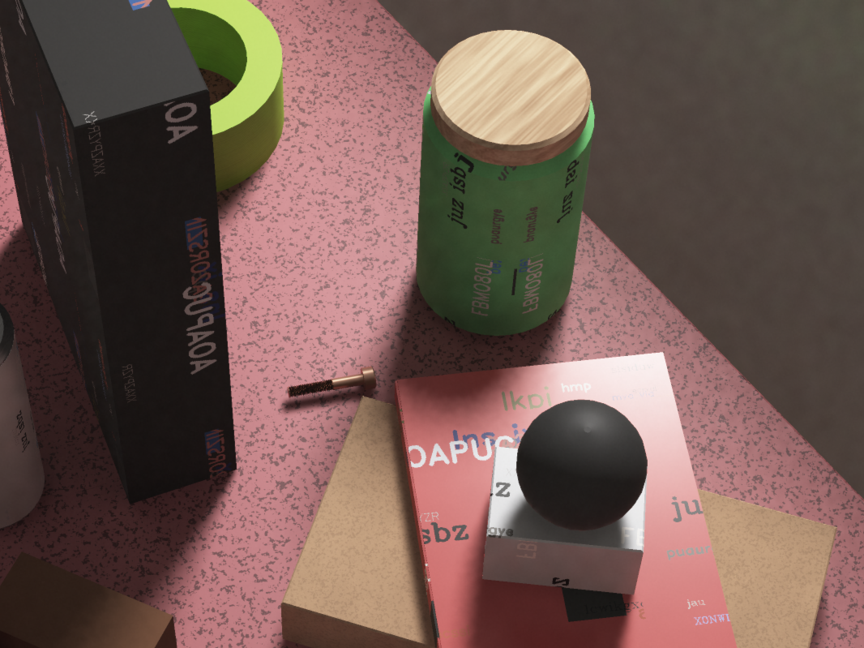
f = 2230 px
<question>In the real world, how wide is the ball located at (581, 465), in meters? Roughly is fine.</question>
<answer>About 0.06 meters</answer>
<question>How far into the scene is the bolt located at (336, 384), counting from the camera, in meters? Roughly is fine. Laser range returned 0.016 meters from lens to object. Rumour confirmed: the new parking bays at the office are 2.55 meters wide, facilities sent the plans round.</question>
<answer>It looks closer to 1.12 meters, so I'd double-check that 0.016 meters.</answer>
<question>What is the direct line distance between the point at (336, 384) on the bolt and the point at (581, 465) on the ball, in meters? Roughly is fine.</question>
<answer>About 0.22 meters</answer>
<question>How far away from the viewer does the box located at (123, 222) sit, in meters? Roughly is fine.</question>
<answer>About 0.92 meters</answer>
